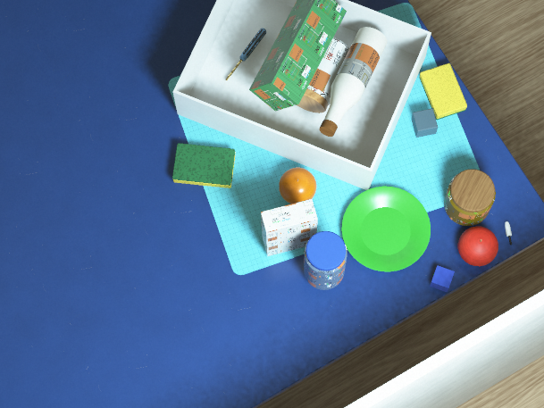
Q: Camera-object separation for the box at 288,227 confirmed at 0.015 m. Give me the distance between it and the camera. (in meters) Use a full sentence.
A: It looks closer to 2.55 m, so I'd double-check that 0.015 m.
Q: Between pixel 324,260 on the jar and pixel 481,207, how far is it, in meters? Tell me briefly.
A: Close to 0.32 m.
